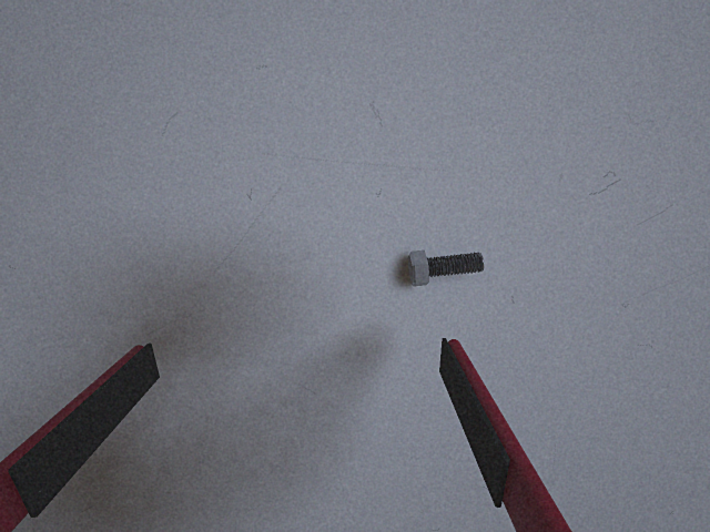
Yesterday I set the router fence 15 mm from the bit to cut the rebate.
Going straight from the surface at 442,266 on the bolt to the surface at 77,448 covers 111 mm.
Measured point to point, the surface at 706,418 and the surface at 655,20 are 173 mm apart.
